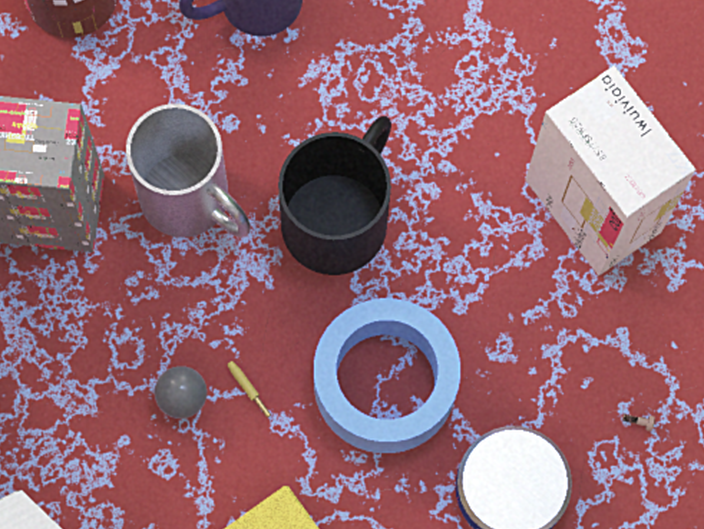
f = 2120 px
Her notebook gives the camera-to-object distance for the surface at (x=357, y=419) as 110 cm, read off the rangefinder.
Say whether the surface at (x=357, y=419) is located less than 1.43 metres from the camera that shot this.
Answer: yes
